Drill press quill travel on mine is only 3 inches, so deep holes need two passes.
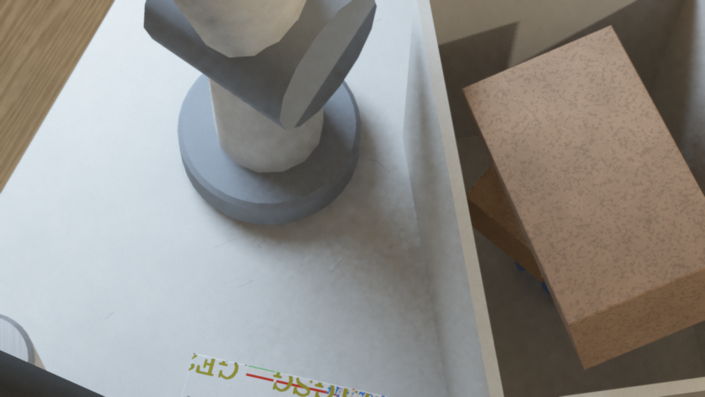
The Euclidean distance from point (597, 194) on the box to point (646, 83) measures 10 inches.
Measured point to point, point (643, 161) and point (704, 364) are 10 inches apart.
